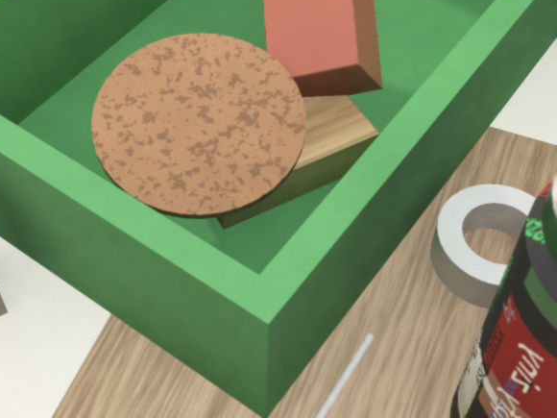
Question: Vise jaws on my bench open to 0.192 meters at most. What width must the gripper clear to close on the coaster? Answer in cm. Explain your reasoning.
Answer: Distance: about 37.1 cm
Edge pixels: (92, 125), (305, 125)
Apparent span = 305 - 92 = 213 px
Focal length: about 890 px
Physical span = distance * apparent span / focal length = 37.1 * 213 / 890 = 8.9 cm
